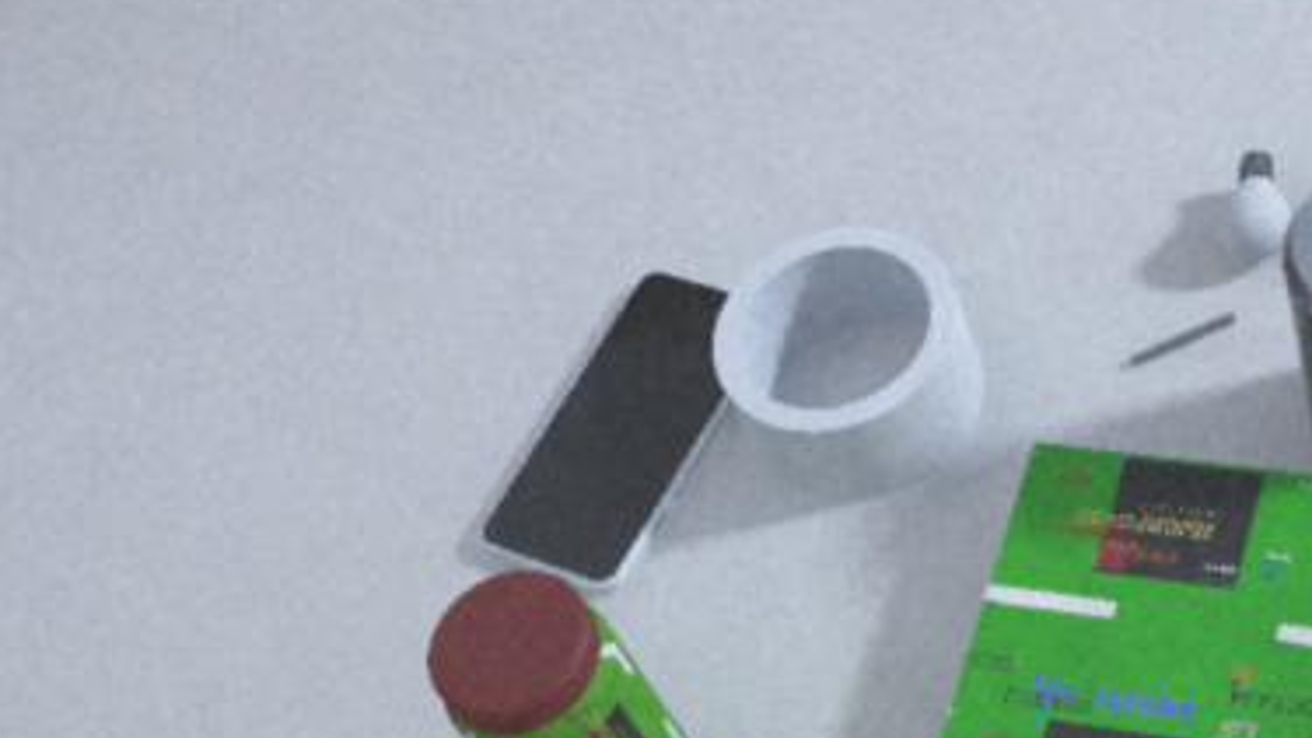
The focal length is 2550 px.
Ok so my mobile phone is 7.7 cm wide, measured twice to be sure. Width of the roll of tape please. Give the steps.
Depth ≈ 95.2 cm
Endpoints: (736, 409), (963, 318)
Span in pixels = sqrt((963 - 736)^2 + (409 - 318)^2) = 245 px
True span = depth * span in pixels / focal length = 95.2 * 245 / 2550 = 9.1 cm
